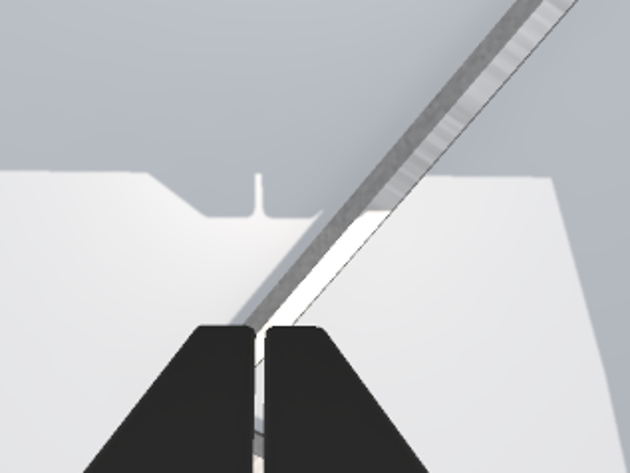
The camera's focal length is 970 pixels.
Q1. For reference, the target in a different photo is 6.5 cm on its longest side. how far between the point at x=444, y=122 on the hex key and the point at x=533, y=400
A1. ~4.9 cm.

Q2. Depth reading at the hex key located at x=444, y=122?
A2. ~10.8 cm.

